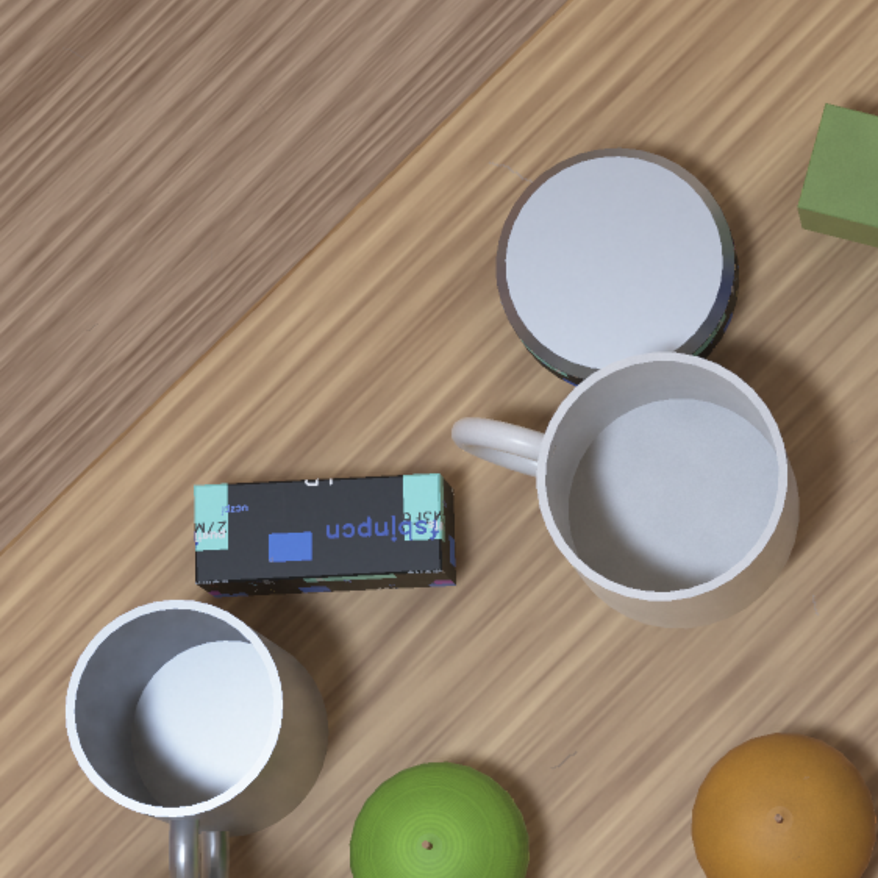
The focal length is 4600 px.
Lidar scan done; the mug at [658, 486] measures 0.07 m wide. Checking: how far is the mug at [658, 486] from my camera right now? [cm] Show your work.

Actual size: about 7.0 cm, as given
Opposite edges: (576, 386), (764, 589)
Apparent size = sqrt((764 - 576)^2 + (589 - 386)^2) = 277 px
Depth = focal length * actual size / apparent size = 4600 * 7.0 / 277 = 116.2 cm
